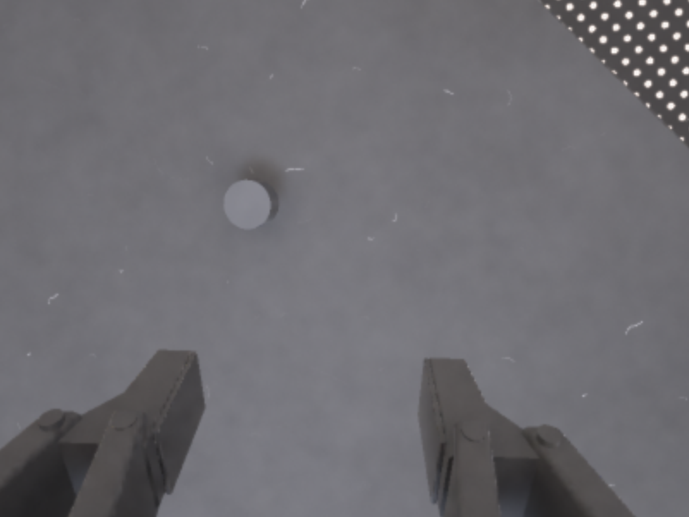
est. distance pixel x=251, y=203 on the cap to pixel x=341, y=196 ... 0.065 meters
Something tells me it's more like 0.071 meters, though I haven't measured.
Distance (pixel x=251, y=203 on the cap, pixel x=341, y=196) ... 0.065 meters
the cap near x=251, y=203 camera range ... 0.326 meters
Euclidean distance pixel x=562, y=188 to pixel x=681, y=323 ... 0.12 meters
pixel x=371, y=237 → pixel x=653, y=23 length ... 0.873 meters
